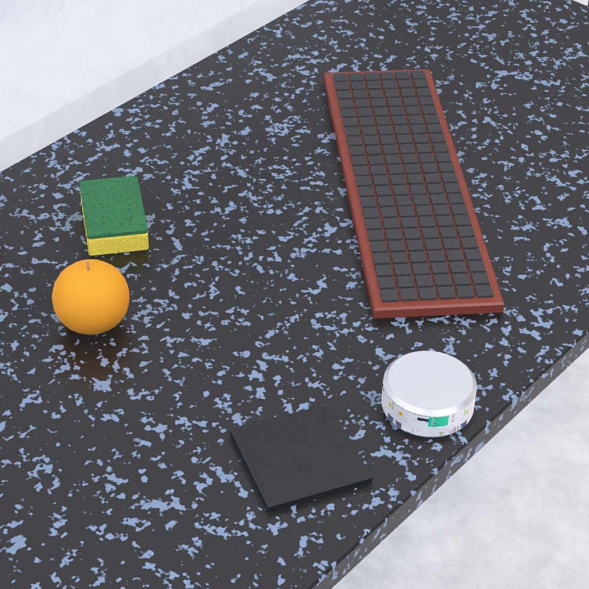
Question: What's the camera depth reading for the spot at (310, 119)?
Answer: 5.5 feet

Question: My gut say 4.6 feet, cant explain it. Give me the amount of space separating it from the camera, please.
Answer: 5.5 feet

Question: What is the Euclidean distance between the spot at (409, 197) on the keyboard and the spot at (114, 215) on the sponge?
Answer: 1 foot

